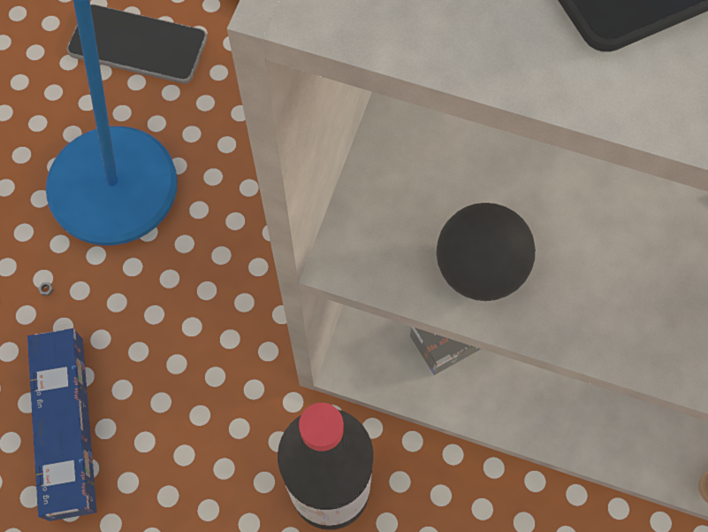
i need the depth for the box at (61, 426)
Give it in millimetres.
Roughly 910 mm from the viewpoint.
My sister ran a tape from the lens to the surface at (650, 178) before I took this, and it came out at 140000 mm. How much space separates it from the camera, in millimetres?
About 706 mm, going by the photo. Is 140000 mm a typo?
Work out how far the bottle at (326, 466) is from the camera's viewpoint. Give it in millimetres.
Looks like 701 mm.
